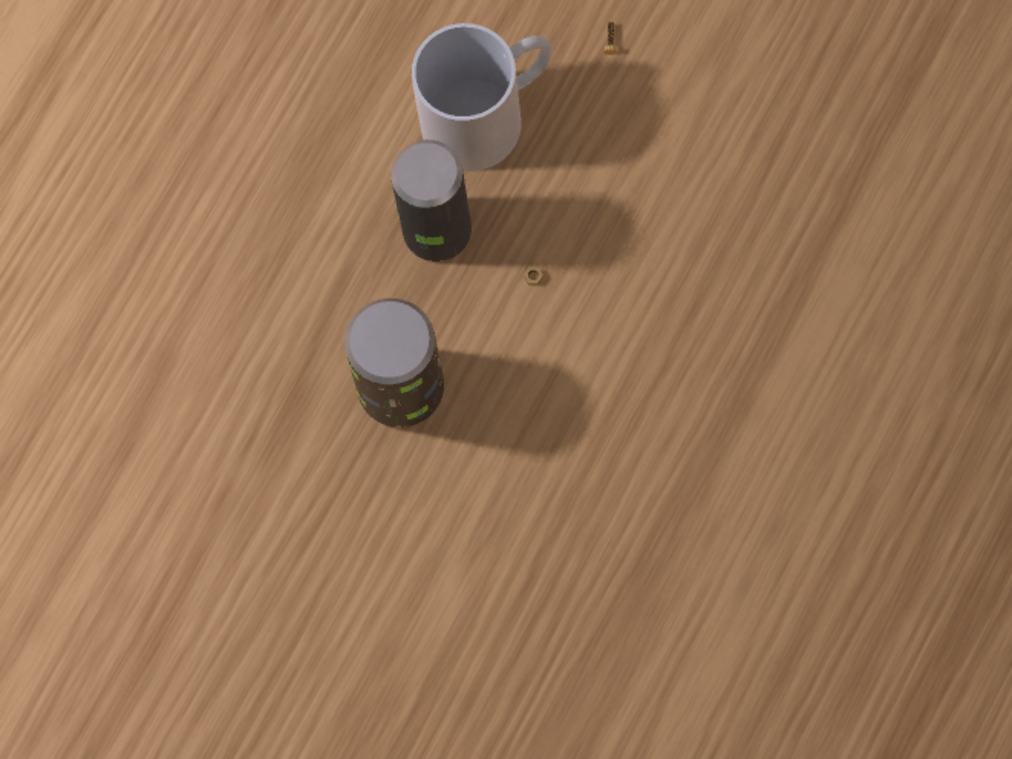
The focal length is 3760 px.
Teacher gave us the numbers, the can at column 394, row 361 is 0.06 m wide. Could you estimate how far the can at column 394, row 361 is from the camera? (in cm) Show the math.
Real size ~ 6.0 cm (from the question)
Opposite edges: (351, 371), (438, 353)
Size in the image = sqrt((438 - 351)**2 + (371 - 353)**2) = 89 px
Distance from the camera = focal length * real size / size in the image = 3760 * 6.0 / 89 = 253.5 cm
